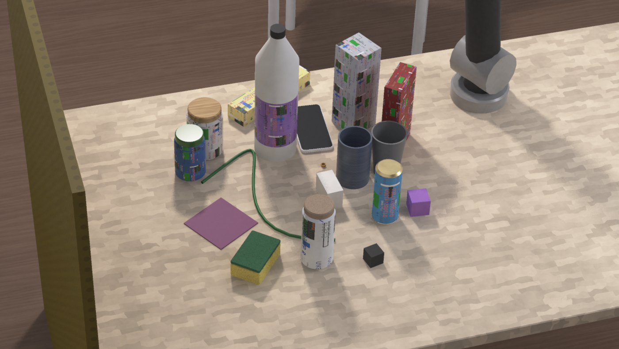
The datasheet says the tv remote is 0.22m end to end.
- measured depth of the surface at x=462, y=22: 4.64m.
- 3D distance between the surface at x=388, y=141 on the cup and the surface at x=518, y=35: 1.49m.
